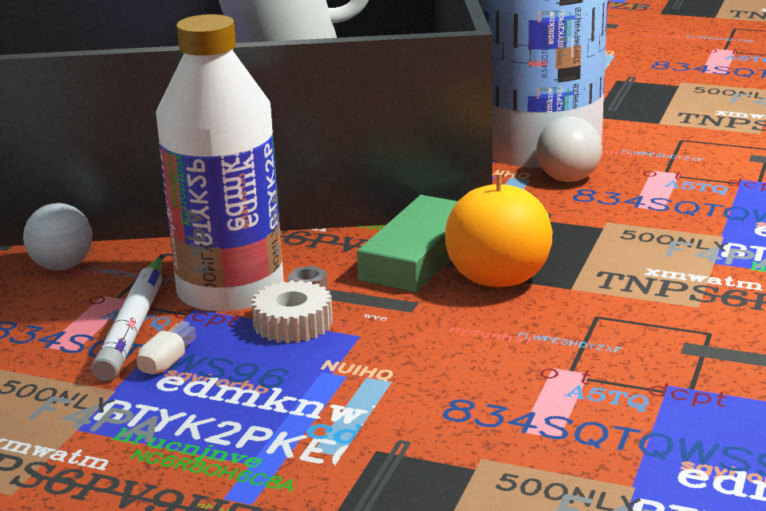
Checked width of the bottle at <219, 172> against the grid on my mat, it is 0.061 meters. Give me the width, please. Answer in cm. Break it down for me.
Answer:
Real size ≈ 6.1 cm (your figure)
So the width is 6.1 cm.
